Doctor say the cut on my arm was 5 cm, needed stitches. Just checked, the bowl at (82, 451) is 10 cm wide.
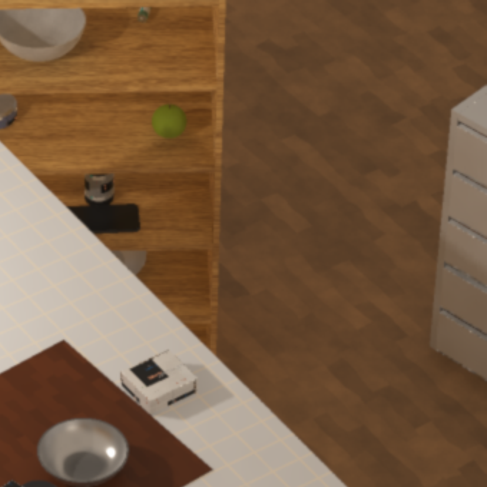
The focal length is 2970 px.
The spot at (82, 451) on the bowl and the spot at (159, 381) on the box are 13 cm apart.
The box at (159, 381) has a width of 7 cm.
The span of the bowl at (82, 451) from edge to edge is 10 cm.
